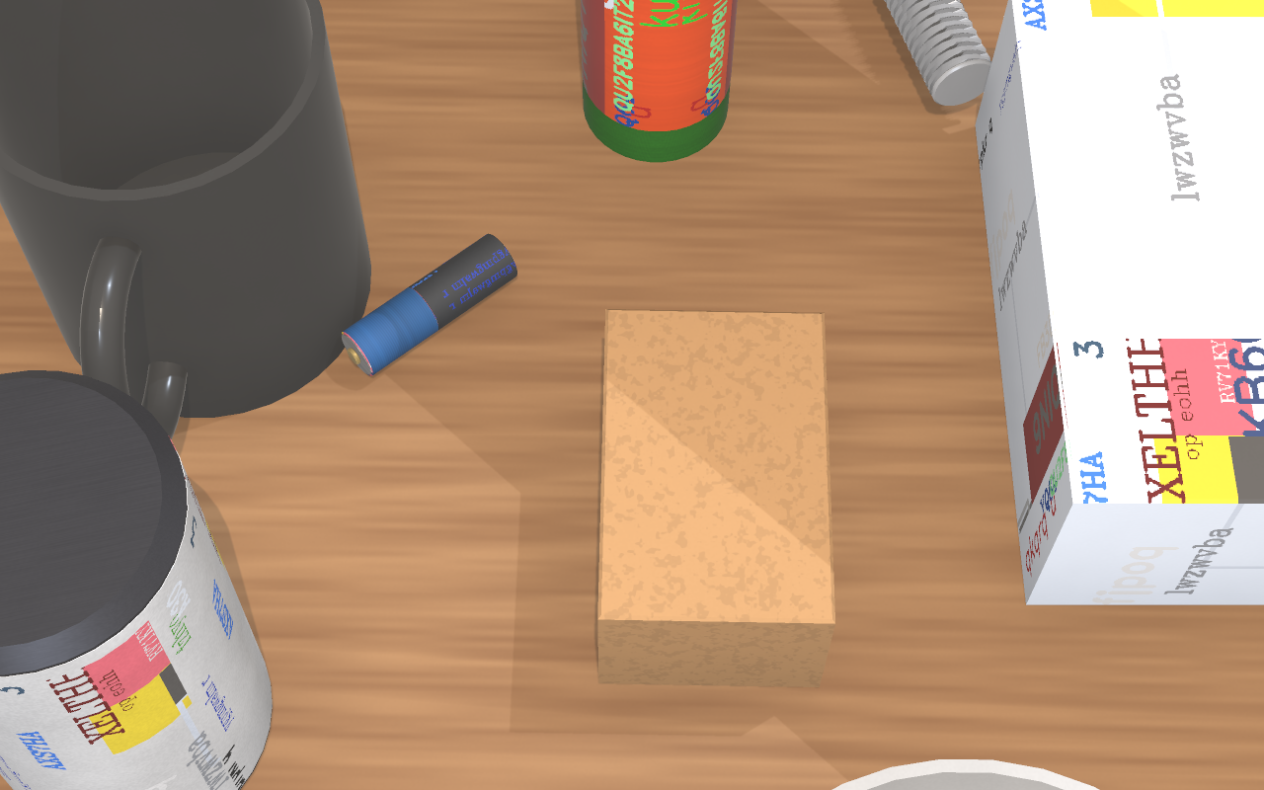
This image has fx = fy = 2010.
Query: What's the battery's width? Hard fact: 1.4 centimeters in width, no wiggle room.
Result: 1.4 centimeters
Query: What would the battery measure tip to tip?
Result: 5.3 centimeters
